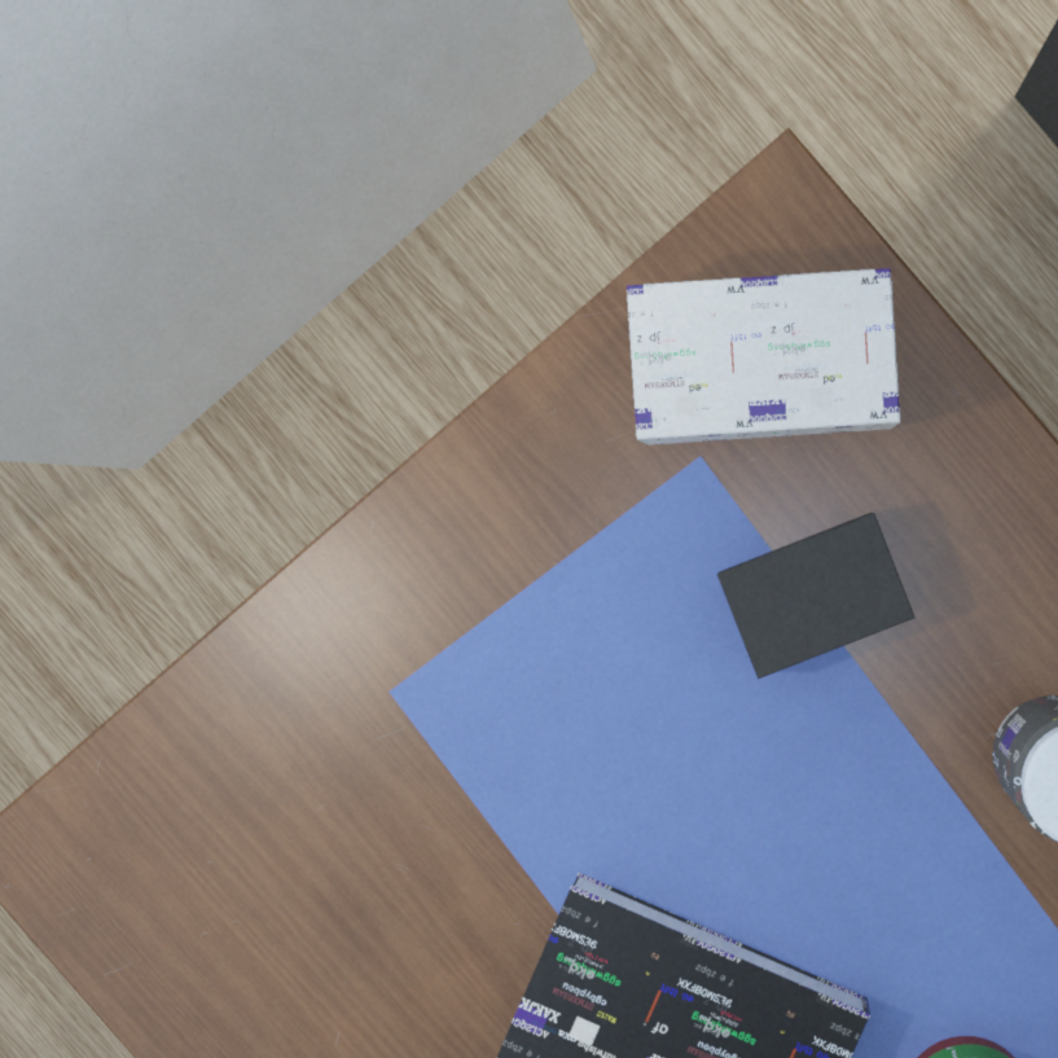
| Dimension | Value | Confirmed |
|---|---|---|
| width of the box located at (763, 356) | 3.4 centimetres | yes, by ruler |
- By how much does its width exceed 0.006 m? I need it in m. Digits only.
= 0.028
